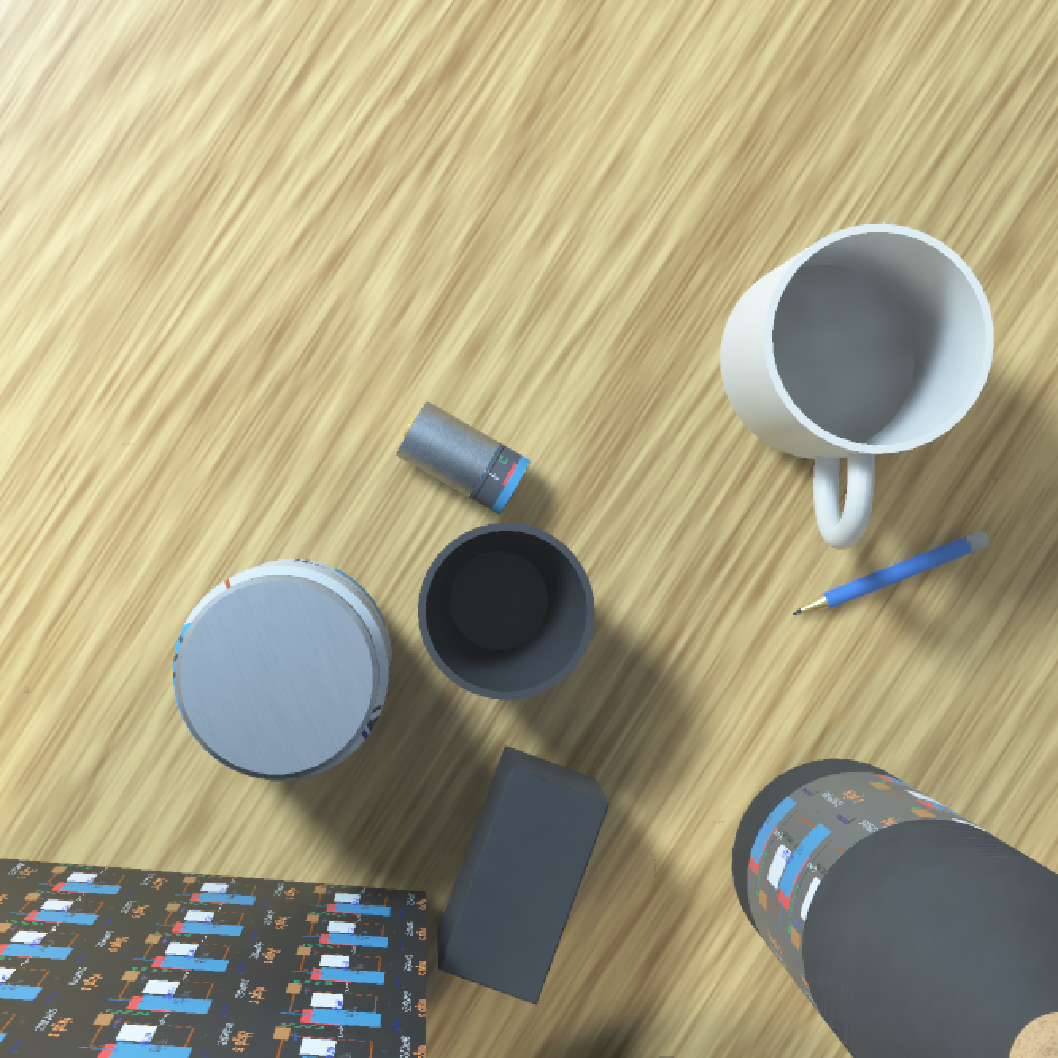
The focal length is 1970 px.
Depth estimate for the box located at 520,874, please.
The depth is 75.9 cm.
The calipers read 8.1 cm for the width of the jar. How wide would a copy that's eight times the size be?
Going by the figure you gave, it's 64.8 cm.
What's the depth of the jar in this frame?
The camera is 72.4 cm from the jar.
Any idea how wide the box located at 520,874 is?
4.5 cm
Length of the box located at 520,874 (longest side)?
9 cm.
